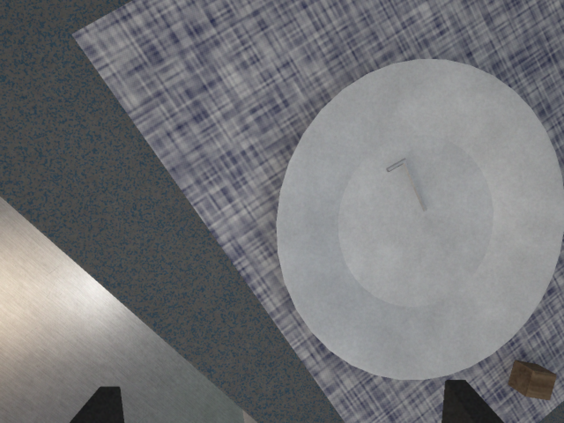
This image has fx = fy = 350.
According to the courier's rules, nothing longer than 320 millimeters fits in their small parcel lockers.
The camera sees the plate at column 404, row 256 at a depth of 264 millimeters.
